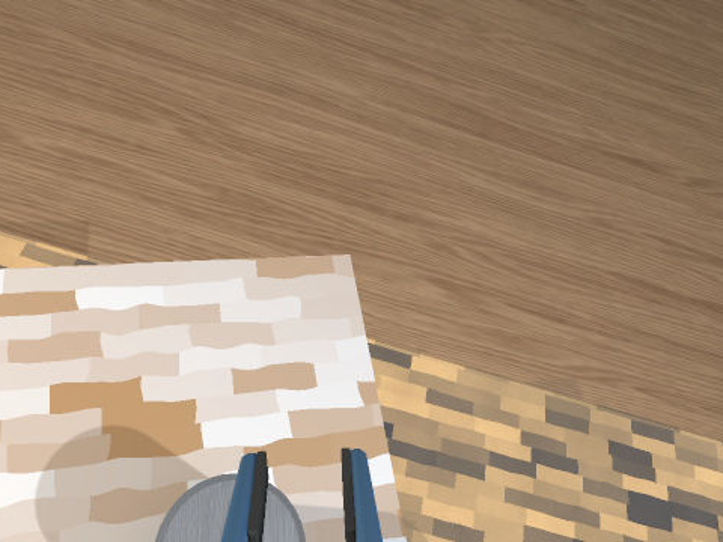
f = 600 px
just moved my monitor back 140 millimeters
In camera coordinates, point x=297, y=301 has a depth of 477 millimeters.
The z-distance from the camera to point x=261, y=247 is 1298 millimeters.
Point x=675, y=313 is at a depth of 1519 millimeters.
